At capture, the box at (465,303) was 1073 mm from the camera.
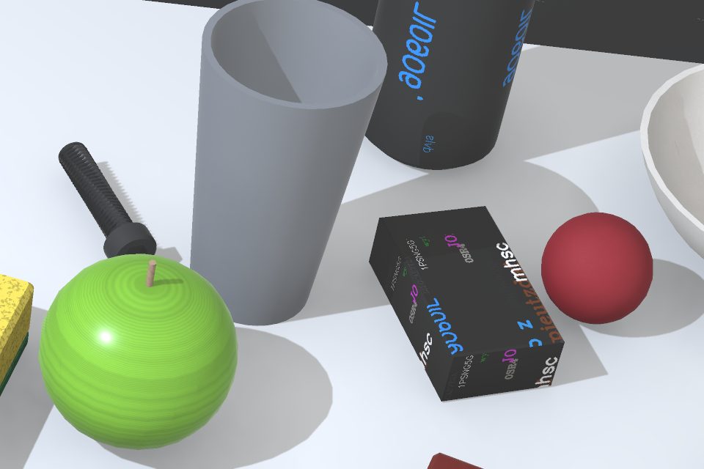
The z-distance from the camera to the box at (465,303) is 1073 mm.
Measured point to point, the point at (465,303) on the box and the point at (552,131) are 187 mm apart.
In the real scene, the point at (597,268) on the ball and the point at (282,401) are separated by 160 mm, point to point.
